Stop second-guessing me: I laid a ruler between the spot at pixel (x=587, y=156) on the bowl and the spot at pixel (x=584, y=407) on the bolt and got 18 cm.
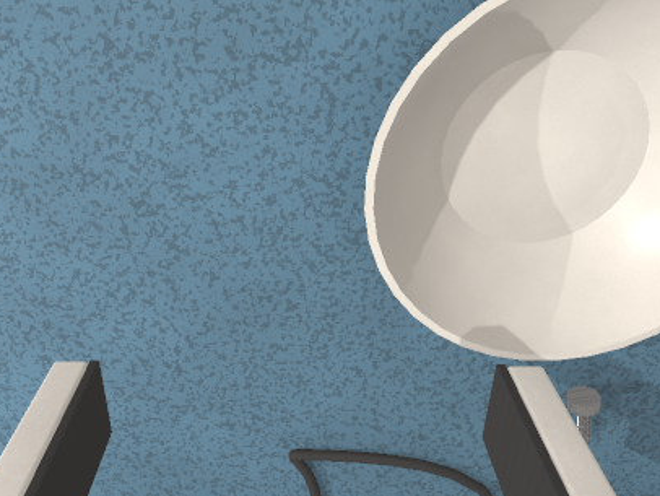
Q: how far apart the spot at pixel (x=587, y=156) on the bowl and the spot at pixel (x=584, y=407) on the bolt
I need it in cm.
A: 18
